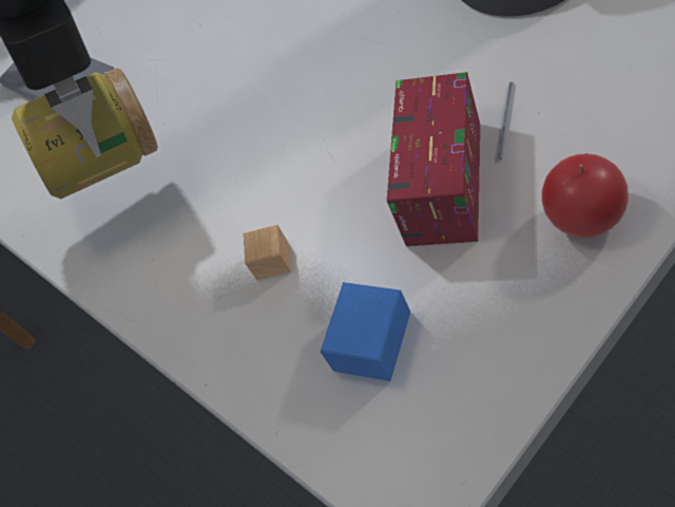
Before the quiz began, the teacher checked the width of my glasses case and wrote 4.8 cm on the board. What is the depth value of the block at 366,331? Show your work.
Physical span ≈ 6.0 cm
Edges: (330, 320), (402, 340)
Span in pixels = sqrt((402 - 330)^2 + (340 - 320)^2) = 75 px
Focal length ≈ 960 px
Distance = focal length * physical span / span in pixels = 960 * 6.0 / 75 = 76.8 cm
